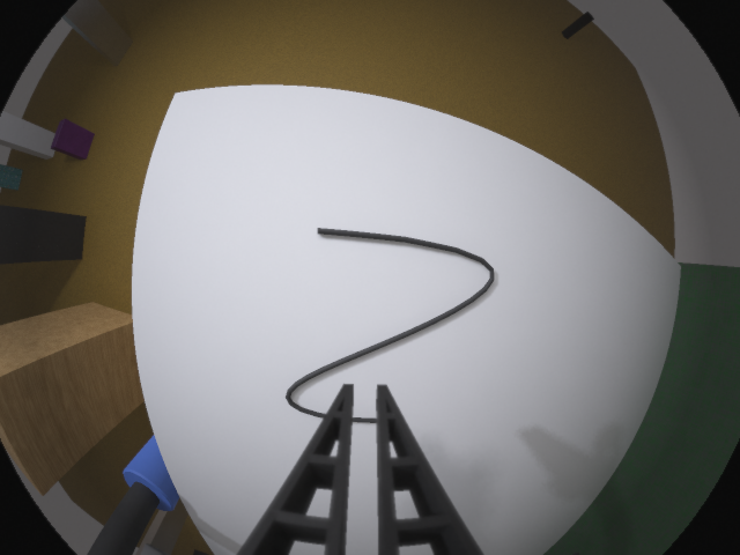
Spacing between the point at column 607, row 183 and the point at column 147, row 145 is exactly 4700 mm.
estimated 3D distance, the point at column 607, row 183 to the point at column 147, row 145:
4700 mm
